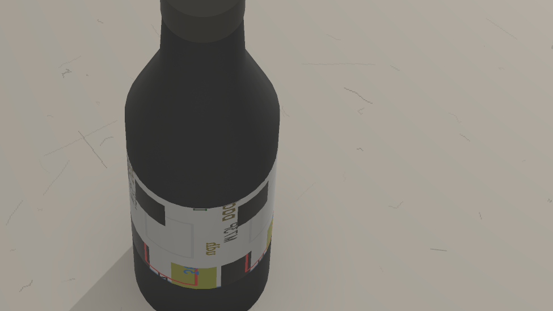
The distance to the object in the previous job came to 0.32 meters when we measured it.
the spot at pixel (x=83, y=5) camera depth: 0.975 meters
